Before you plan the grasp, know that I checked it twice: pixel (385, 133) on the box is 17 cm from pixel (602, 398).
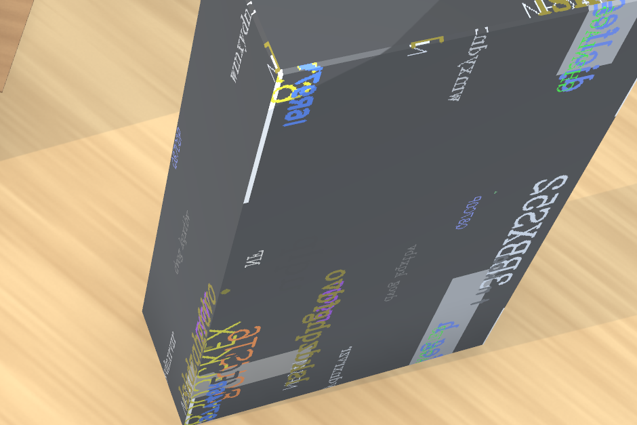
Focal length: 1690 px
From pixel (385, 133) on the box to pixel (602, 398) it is 17 cm.
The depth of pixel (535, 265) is 52.2 cm.
